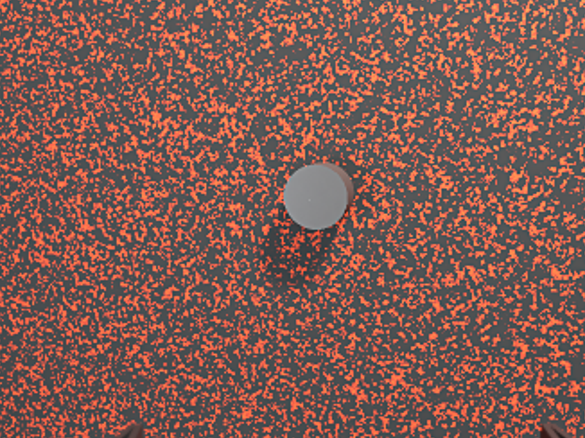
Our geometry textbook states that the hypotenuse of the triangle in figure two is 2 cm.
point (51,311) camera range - 52 cm
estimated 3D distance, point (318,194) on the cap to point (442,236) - 9.1 cm
